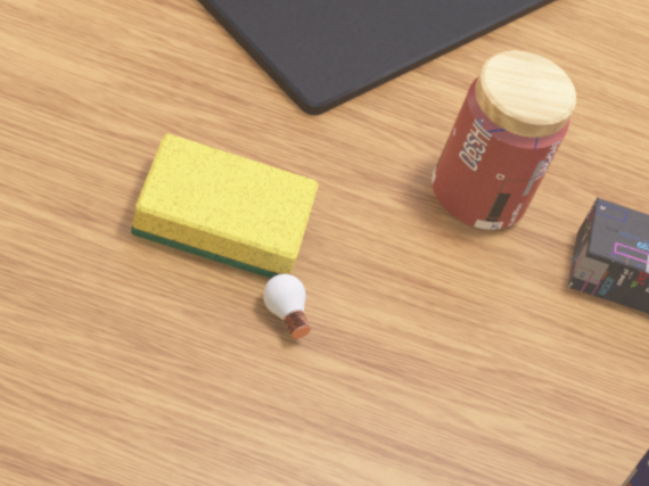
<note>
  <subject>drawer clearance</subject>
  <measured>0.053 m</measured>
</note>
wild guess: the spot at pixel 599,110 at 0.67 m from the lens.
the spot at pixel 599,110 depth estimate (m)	1.065
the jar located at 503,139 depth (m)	0.909
